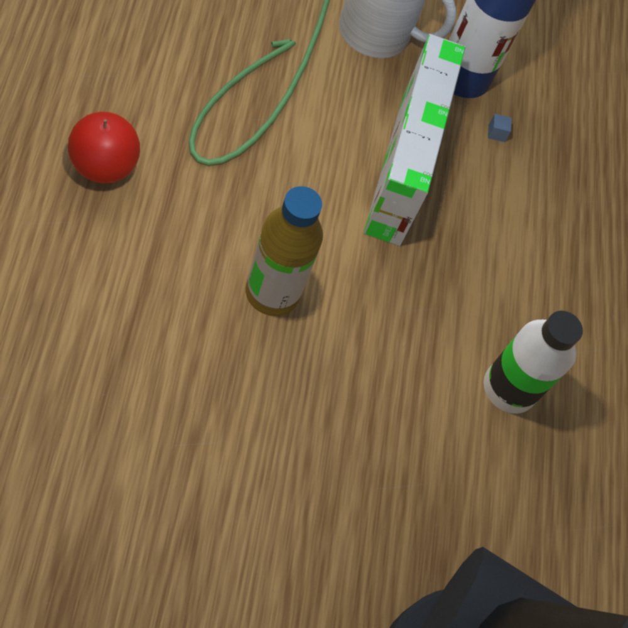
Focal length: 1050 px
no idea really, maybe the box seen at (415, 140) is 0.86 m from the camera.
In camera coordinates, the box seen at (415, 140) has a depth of 0.94 m.
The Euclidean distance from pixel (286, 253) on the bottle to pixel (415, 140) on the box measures 0.18 m.
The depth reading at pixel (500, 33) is 1.01 m.
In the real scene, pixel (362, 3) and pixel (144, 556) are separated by 0.58 m, point to point.
